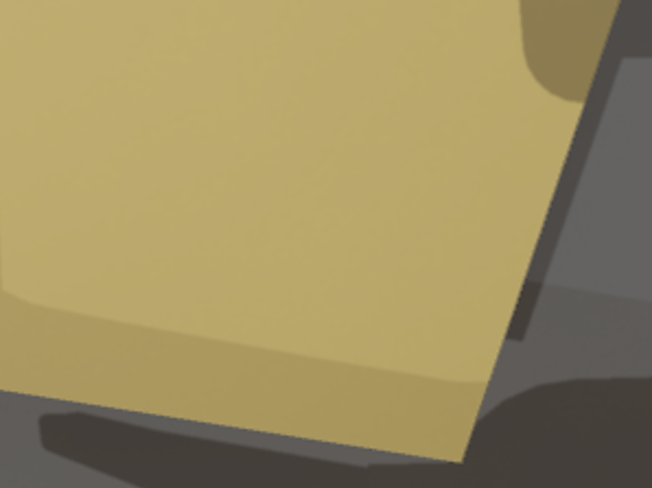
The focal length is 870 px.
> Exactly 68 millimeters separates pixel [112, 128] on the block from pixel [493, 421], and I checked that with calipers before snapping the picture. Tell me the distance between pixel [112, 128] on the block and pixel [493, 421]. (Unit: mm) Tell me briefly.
The distance from pixel [112, 128] on the block to pixel [493, 421] is 68 millimeters.
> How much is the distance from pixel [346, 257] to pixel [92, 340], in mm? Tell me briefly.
The distance from pixel [346, 257] to pixel [92, 340] is 22 millimeters.
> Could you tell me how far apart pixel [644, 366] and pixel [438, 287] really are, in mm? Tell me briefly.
The vector from pixel [644, 366] to pixel [438, 287] has a length of 49 millimeters.
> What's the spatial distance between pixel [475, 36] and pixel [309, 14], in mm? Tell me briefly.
The 3D distance between pixel [475, 36] and pixel [309, 14] comes to 12 millimeters.
